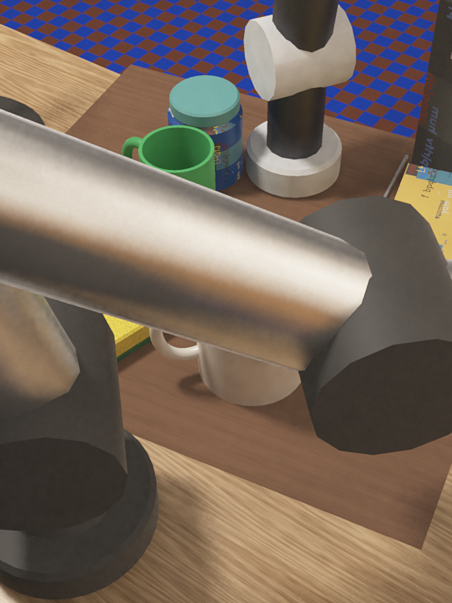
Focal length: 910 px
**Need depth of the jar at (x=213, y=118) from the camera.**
approx. 83.1 centimetres

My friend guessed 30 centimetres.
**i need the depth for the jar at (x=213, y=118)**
approx. 83.1 centimetres

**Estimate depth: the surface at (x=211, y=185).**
approx. 80.4 centimetres

